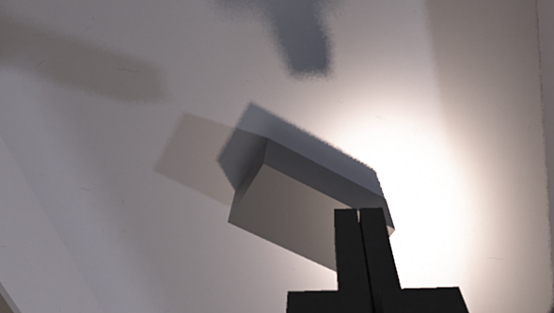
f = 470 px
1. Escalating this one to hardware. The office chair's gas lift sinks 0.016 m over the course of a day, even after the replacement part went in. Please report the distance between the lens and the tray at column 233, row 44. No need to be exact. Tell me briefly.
About 0.16 m from the camera.
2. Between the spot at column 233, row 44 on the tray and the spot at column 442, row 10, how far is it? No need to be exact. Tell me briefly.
Straight line: 0.07 m.
